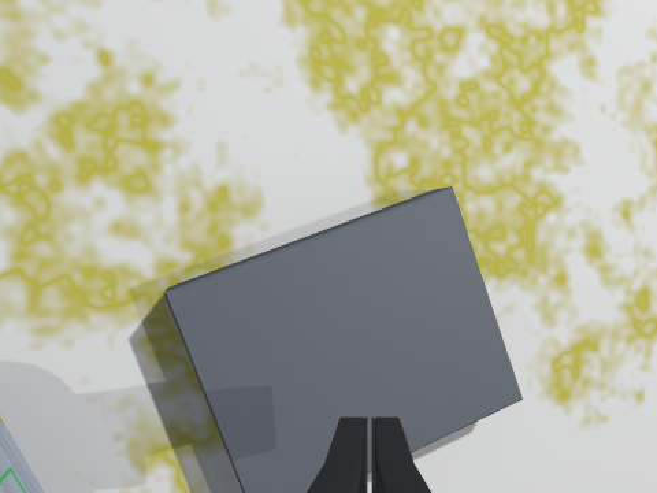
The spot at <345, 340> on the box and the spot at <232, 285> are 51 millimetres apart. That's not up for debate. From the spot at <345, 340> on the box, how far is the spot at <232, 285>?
From what you told me, 51 millimetres.
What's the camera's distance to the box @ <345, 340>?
It's 241 millimetres away.
